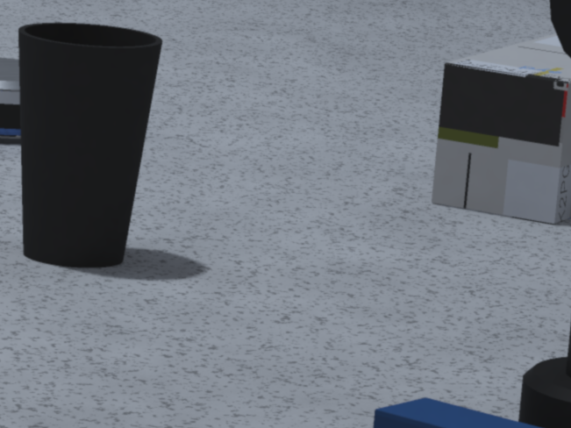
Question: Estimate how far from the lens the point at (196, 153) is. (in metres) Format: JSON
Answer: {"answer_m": 2.34}

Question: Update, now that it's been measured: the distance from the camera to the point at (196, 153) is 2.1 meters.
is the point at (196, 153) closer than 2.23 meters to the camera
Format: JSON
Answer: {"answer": true}

